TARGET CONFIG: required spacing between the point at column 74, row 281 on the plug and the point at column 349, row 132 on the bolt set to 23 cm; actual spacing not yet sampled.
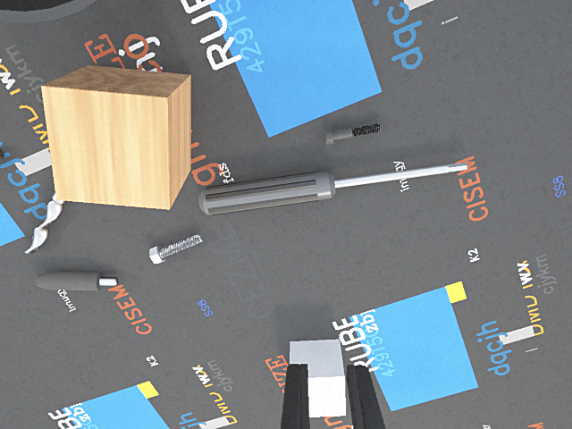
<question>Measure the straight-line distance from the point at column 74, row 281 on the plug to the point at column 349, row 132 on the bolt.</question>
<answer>18.7 cm</answer>
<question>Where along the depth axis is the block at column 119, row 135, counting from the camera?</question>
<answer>20.8 cm</answer>
